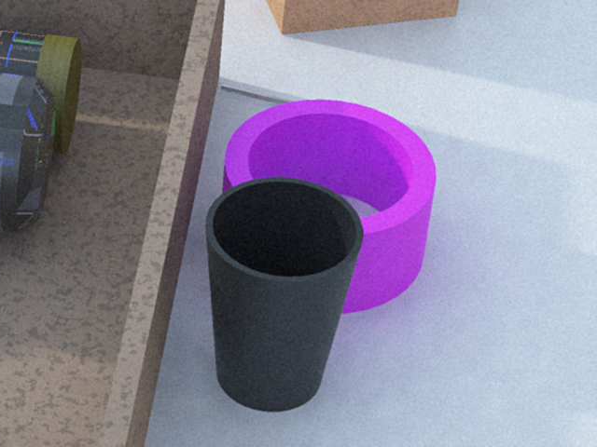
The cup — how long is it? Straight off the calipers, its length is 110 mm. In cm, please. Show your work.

Actual size ≈ 11.0 cm (your figure)
So the length is 11.0 cm.
